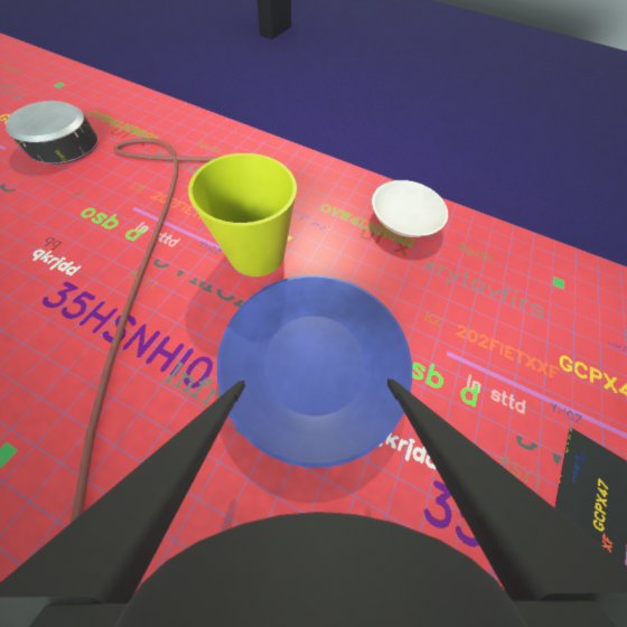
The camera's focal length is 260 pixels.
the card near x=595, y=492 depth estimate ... 8.2 in
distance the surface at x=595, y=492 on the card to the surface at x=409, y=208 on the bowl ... 12.8 in
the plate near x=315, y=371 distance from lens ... 9.3 in
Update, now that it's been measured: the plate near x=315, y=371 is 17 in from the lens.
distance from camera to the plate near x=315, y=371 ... 17 in
